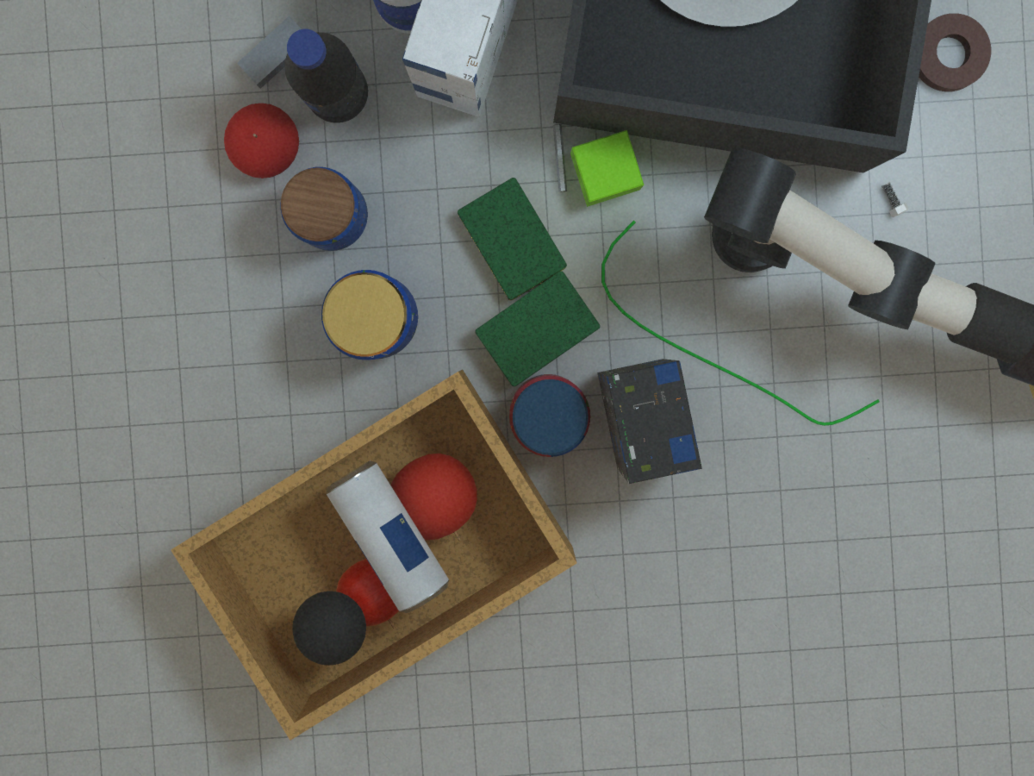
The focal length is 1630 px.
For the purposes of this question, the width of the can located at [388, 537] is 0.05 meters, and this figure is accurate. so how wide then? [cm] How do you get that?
Actual span = 5.0 cm (as stated)
So the width is 5.0 cm.
